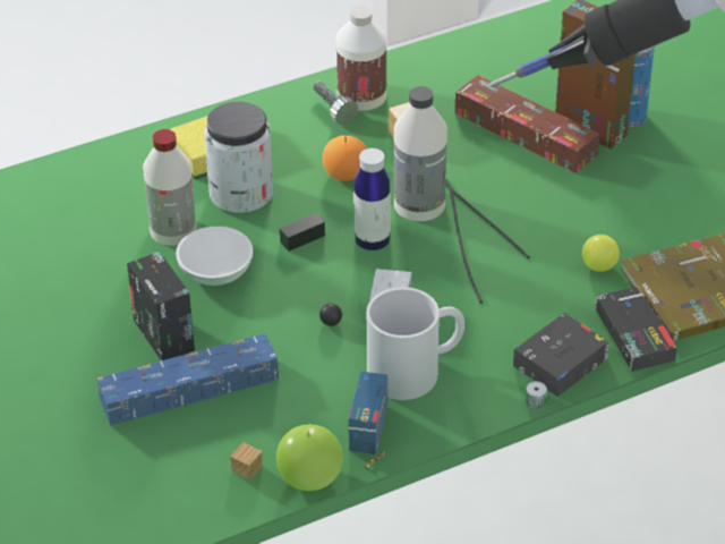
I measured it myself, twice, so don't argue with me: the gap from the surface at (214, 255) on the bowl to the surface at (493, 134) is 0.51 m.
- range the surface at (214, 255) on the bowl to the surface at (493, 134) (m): 0.51
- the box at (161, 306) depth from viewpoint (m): 2.75
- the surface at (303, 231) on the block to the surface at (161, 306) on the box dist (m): 0.31
